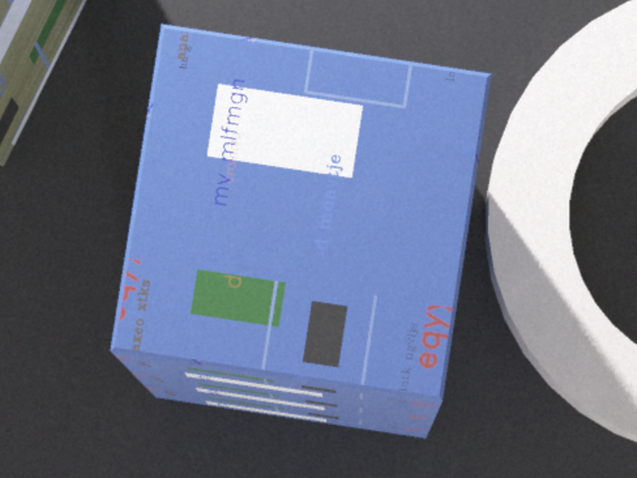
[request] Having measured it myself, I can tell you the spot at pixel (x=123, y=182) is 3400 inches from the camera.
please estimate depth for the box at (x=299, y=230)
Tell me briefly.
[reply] 33.3 inches, roughly.
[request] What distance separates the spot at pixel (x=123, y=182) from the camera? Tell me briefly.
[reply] 3400 inches can't be right. It looks like about 41.1 inches.
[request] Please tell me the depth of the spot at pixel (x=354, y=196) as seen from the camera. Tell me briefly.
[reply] The spot at pixel (x=354, y=196) sits about 33.3 inches away.
